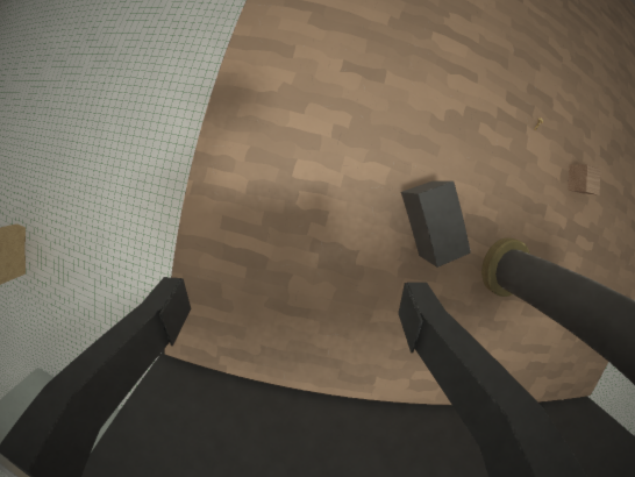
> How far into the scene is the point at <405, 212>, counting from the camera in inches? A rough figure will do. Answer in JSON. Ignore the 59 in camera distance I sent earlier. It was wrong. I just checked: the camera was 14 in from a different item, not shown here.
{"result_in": 15}
